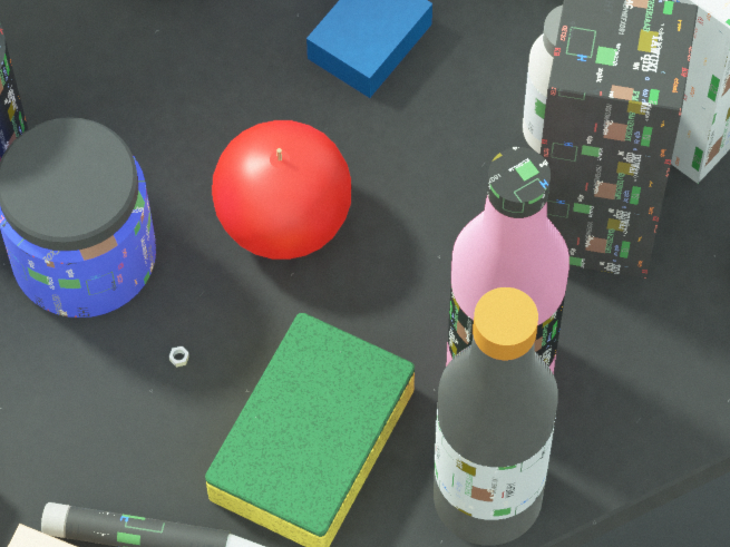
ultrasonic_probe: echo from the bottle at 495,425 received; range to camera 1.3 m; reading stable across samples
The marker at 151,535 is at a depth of 1.43 m.
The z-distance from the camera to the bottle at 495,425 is 1.3 m.
